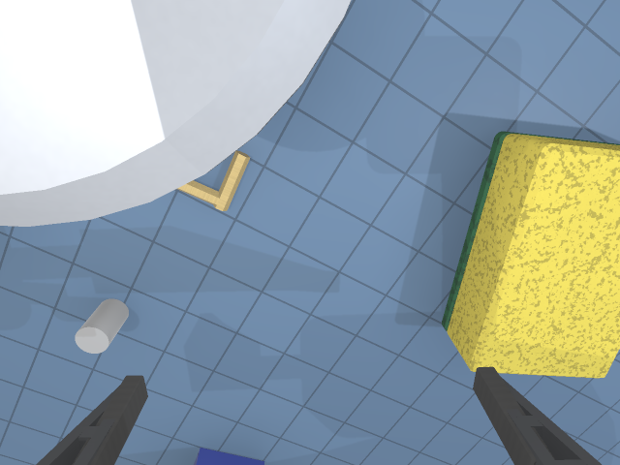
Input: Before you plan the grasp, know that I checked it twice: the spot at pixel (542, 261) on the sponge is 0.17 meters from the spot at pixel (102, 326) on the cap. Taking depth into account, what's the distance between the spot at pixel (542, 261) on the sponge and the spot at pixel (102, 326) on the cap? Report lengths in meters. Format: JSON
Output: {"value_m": 0.17}
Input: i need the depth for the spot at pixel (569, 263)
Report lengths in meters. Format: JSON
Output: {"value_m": 0.136}
